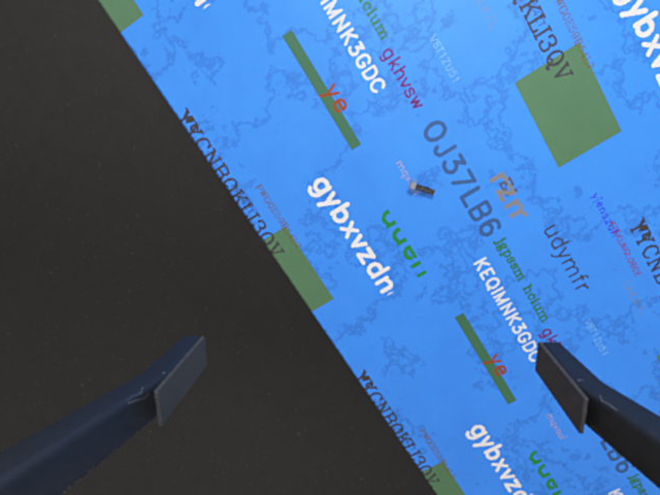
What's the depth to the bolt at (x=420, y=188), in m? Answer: ~0.38 m
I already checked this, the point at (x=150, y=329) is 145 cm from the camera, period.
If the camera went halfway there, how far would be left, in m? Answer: 0.725 m
